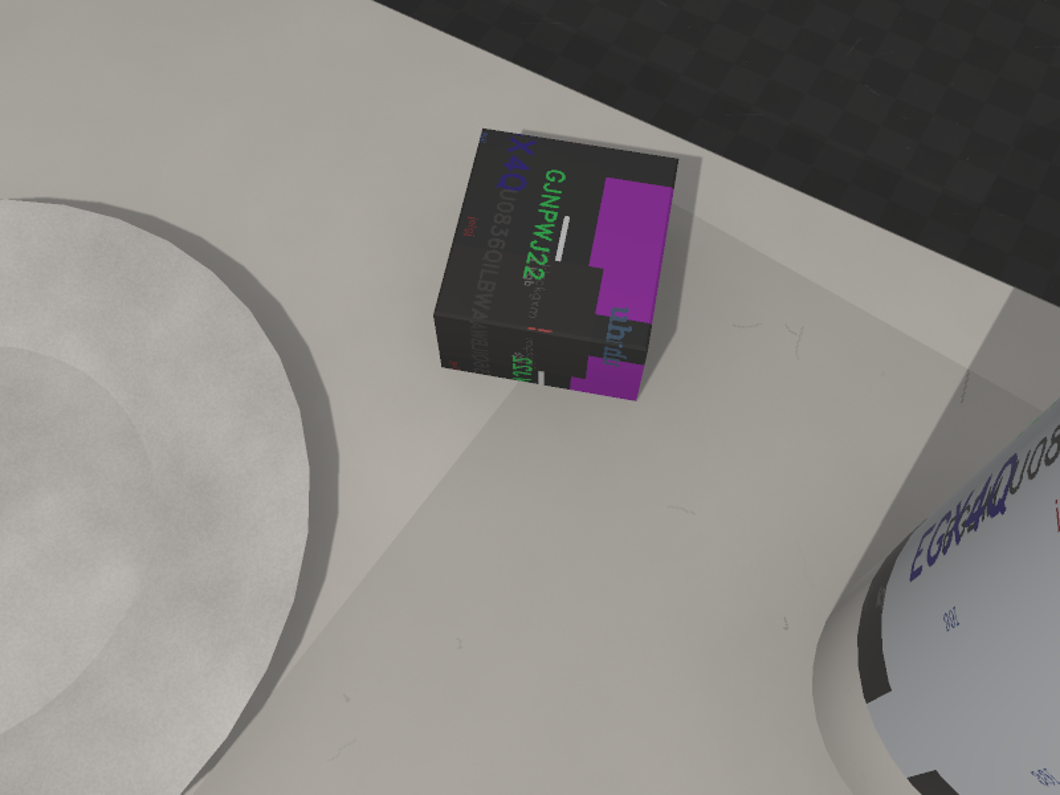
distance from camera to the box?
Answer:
I'd say 279 millimetres.
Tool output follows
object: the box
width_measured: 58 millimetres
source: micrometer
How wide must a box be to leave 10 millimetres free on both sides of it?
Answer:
Going by the figure you gave, it's 78 millimetres.
